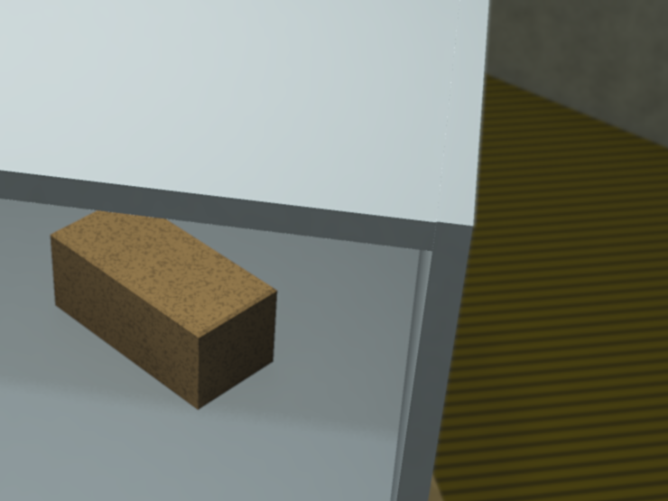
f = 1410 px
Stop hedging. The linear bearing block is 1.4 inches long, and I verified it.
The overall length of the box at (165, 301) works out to 2.7 inches.
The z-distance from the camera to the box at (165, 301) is 14.7 inches.
